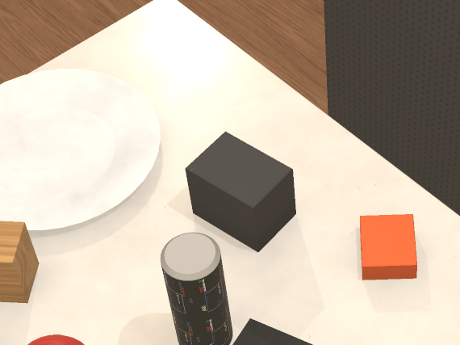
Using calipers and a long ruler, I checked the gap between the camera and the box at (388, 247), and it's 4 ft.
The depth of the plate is 4 ft.
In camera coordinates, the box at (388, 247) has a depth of 4 ft.
